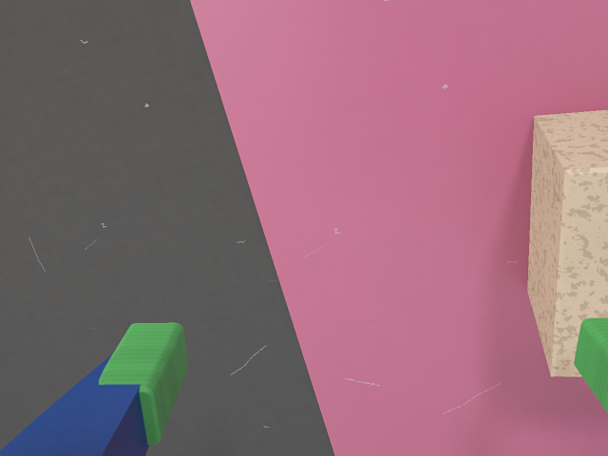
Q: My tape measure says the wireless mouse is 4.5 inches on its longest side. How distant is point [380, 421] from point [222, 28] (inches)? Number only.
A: 5.8
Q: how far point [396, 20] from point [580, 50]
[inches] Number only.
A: 1.8
